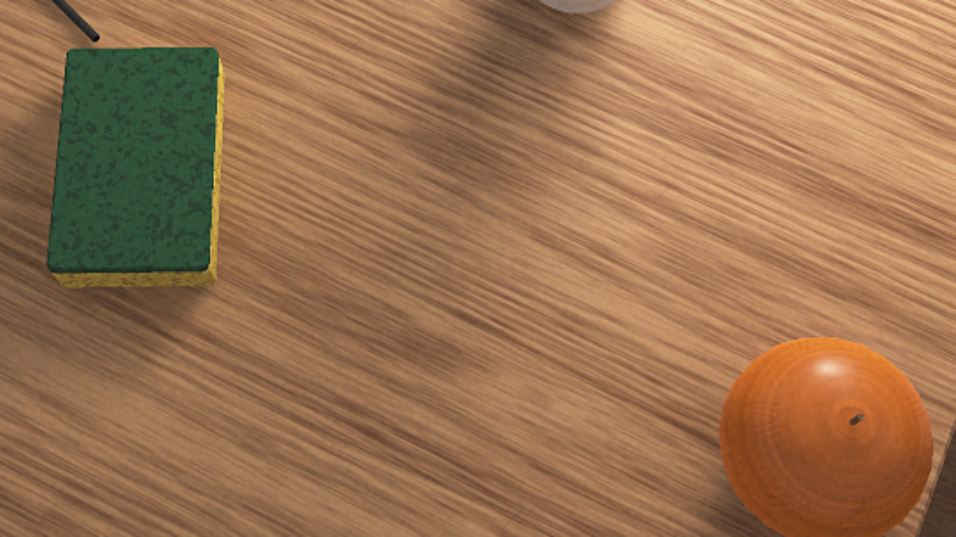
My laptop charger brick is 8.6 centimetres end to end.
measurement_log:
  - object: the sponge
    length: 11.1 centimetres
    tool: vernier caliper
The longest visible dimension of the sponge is 11.1 centimetres.
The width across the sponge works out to 7.3 centimetres.
